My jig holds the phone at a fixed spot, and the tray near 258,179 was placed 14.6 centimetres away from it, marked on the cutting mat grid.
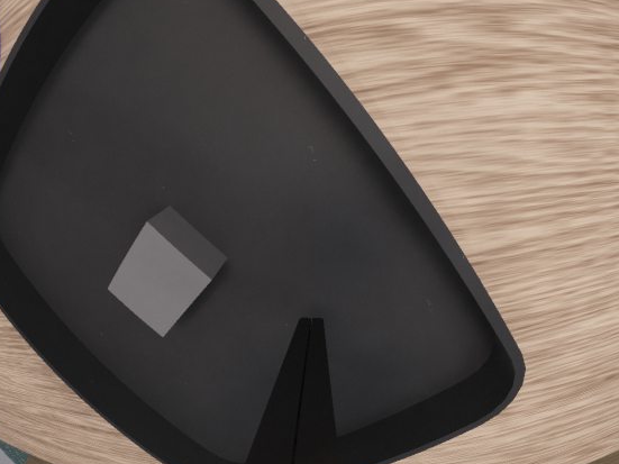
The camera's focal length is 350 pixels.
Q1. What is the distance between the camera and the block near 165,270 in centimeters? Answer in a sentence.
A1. The camera is 14.4 cm from the block near 165,270.

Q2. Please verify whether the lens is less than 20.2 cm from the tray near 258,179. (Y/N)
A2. Y

